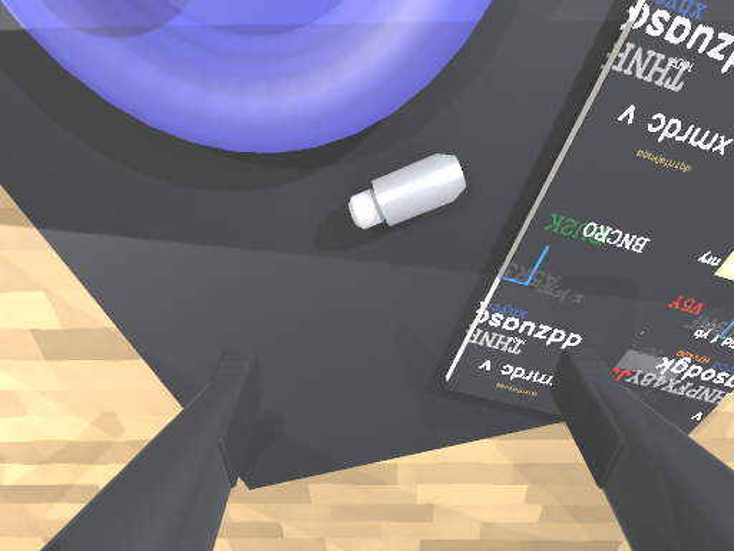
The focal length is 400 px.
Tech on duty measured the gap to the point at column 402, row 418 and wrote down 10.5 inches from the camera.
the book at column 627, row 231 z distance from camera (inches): 7.4
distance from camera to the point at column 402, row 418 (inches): 10.5
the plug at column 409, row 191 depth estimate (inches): 6.7
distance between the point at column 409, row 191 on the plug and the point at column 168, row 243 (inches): 5
